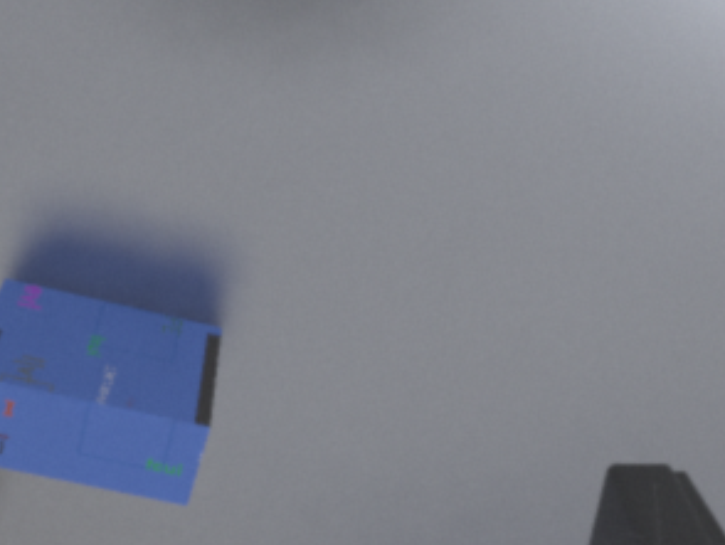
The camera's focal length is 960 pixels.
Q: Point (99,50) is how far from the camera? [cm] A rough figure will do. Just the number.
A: 27
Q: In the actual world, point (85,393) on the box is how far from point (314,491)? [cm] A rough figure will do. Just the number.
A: 11
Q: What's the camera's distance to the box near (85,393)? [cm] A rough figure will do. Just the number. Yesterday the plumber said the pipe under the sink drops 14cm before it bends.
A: 26
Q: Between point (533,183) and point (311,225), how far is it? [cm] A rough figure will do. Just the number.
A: 7
